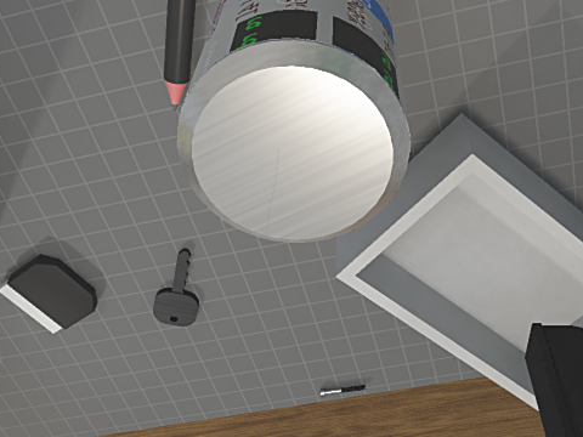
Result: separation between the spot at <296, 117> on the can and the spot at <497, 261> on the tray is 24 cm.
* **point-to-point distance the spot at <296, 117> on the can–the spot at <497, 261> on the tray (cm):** 24
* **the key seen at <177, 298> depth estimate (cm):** 42
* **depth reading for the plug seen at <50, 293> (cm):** 42
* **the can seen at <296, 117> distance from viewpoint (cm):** 19
